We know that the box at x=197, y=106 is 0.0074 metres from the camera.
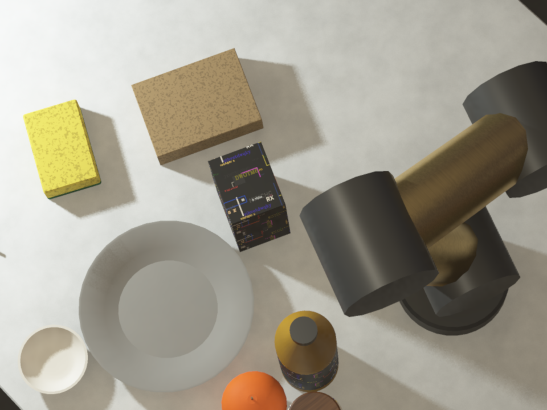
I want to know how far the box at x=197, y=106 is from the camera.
0.0074 metres can't be right. It looks like about 2.11 metres.
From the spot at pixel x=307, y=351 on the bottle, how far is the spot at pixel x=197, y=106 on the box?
Approx. 0.38 metres
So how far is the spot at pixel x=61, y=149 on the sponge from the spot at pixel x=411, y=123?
Approx. 0.43 metres
